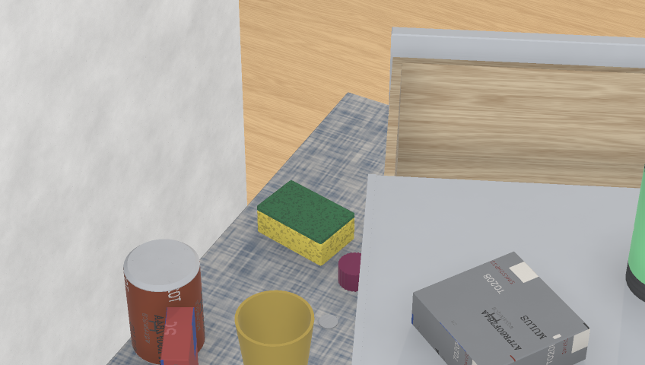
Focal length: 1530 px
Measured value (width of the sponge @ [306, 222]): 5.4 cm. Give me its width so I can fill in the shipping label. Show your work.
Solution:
Actual size = 5.4 cm (as stated)
No estimate is needed, so the answer is 5.4 cm.
